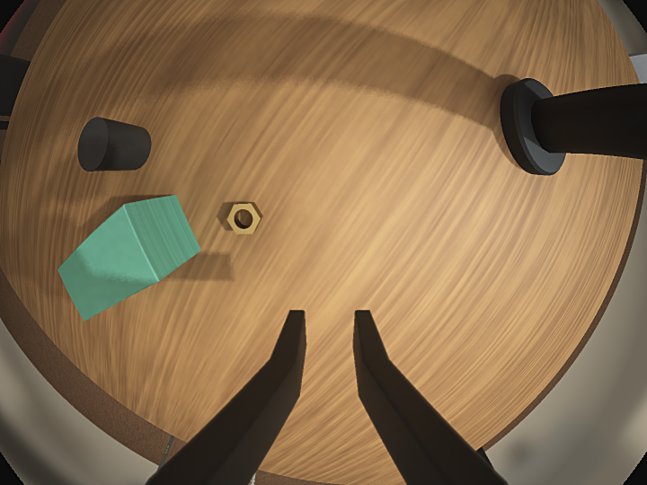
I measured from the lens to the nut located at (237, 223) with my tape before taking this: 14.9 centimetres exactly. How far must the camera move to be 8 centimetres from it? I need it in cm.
6.9 centimetres
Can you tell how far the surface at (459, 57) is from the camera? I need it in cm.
approx. 12.9 centimetres
